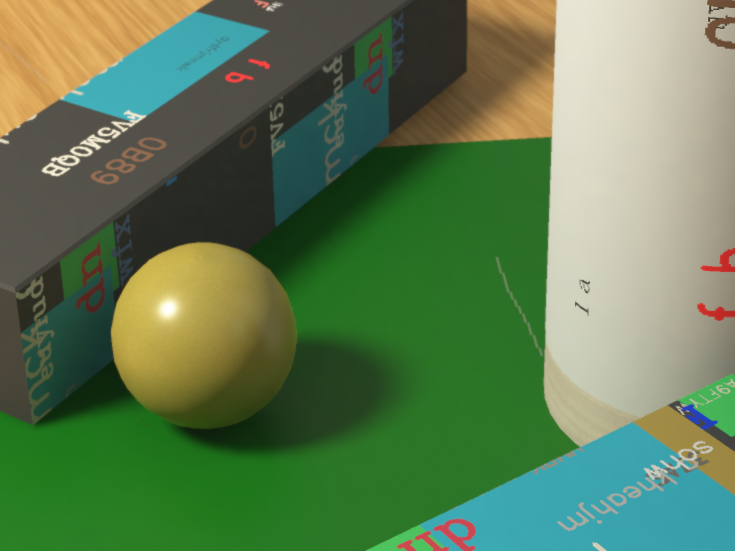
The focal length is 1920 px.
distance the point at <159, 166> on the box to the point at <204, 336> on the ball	63 millimeters
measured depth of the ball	393 millimeters
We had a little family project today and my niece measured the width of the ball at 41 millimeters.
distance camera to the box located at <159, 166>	472 millimeters
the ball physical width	41 millimeters
